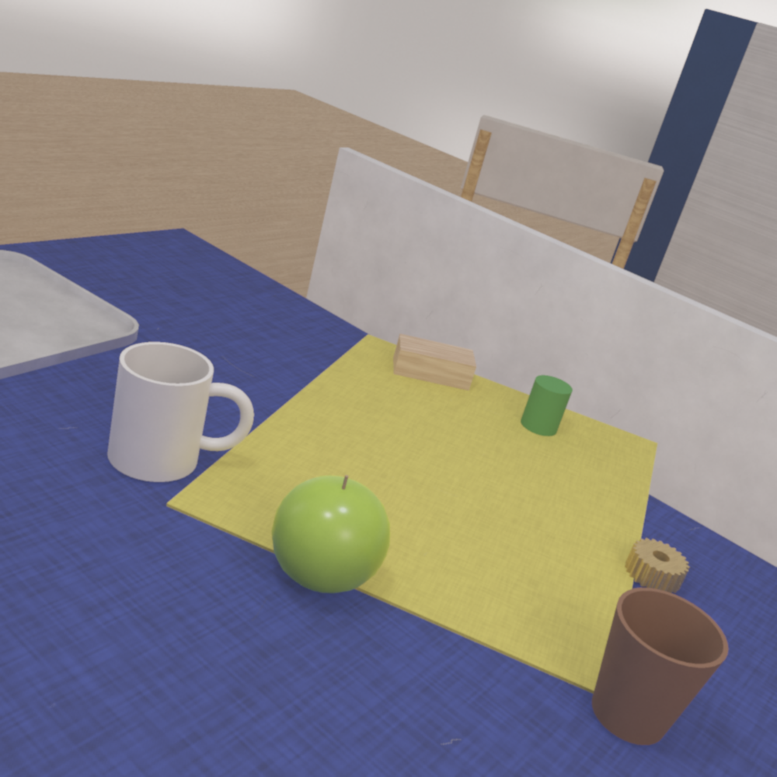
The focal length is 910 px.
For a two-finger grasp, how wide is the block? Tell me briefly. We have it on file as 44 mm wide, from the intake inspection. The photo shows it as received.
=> 44 mm wide.
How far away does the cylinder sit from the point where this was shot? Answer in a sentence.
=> It's 887 mm away.
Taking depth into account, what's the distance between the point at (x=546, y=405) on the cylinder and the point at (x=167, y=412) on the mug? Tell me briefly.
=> Straight line: 391 mm.
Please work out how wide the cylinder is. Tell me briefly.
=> 37 mm
